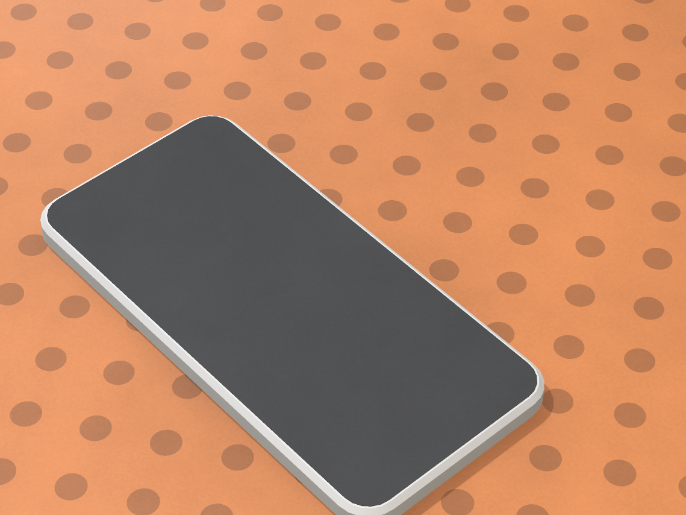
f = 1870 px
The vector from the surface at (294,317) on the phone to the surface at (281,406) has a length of 3.1 cm.
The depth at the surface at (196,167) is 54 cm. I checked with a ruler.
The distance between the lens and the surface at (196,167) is 54 cm.
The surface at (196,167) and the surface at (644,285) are 13.2 cm apart.
